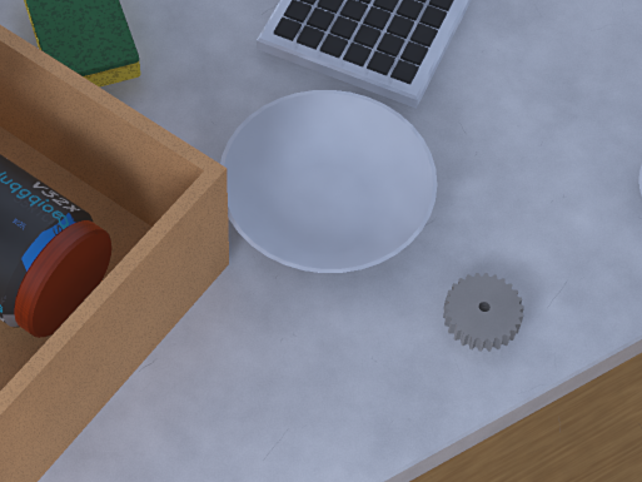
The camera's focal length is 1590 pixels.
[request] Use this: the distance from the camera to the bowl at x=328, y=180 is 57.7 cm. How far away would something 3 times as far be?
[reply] 173.1 cm
